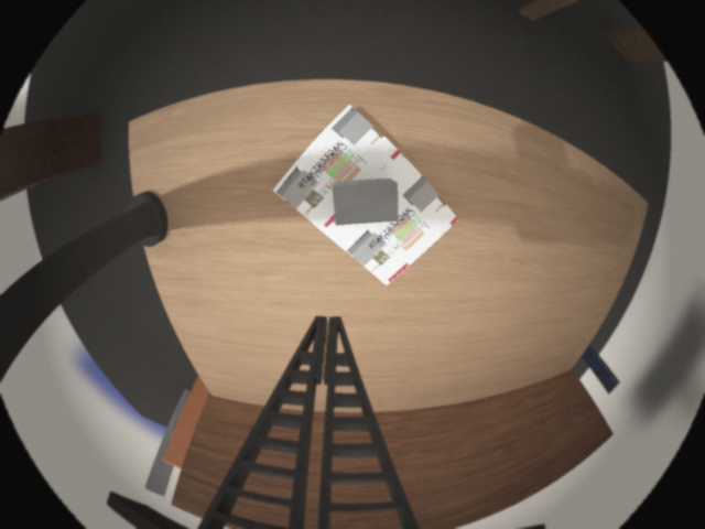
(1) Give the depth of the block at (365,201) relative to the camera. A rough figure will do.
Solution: 22 centimetres
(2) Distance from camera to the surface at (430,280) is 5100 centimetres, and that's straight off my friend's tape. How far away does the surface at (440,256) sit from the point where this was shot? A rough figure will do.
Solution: 32 centimetres
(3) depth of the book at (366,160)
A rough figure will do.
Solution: 24 centimetres
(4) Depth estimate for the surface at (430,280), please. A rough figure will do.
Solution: Roughly 34 centimetres. The 5100 centimetres figure must have the wrong number or unit.
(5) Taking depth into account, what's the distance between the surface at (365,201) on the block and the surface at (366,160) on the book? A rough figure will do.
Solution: 6 centimetres
